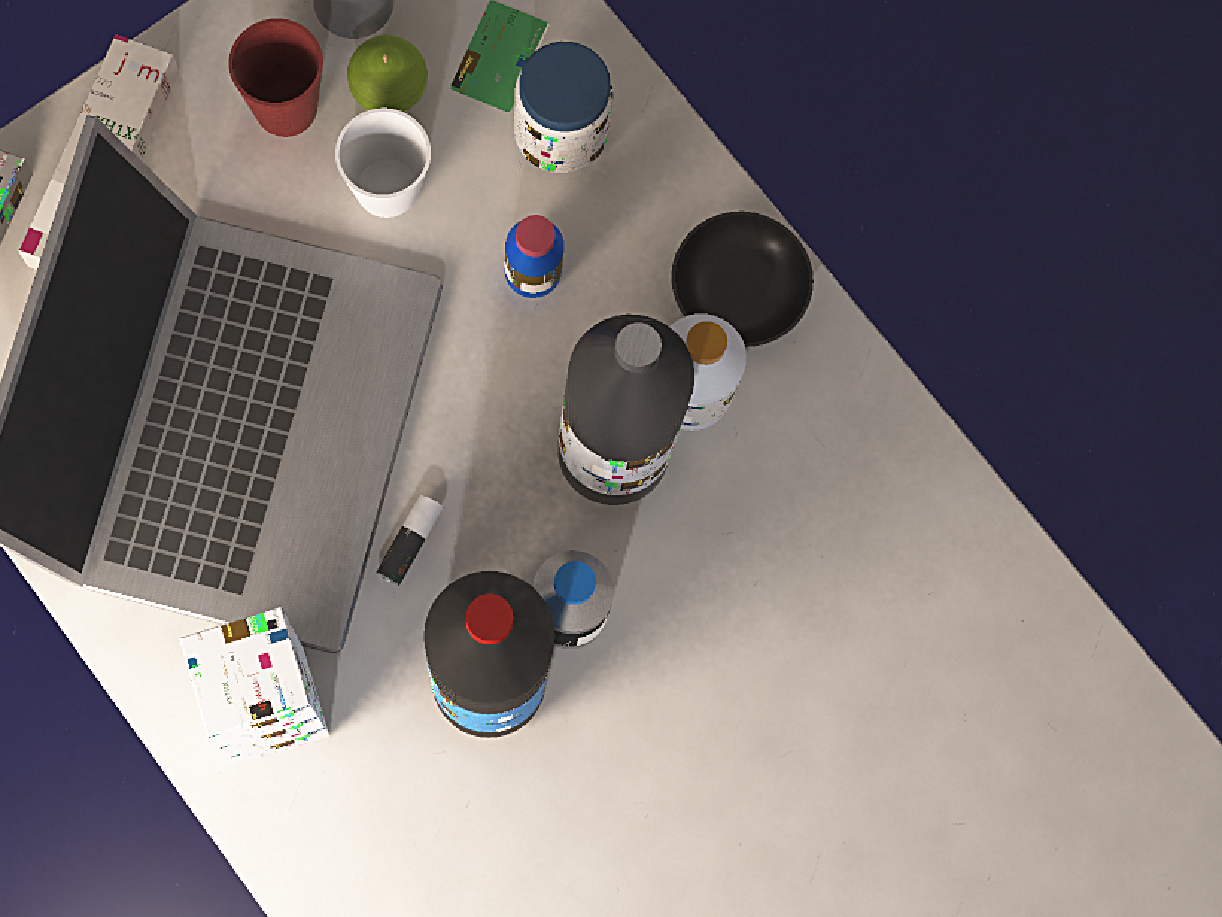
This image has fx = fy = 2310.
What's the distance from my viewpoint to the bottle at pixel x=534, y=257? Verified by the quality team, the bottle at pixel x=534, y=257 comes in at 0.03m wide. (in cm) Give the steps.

Real size = 3.0 cm, as given
Endpoints: (505, 256), (562, 256)
Size in the image = 562 - 505 = 57 px
Depth = focal length * real size / size in the image = 2310 * 3.0 / 57 = 121.6 cm
